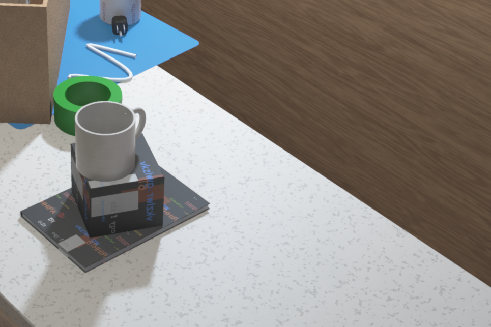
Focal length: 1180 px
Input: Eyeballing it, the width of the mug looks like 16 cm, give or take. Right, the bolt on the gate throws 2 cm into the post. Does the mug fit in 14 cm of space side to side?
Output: Yes
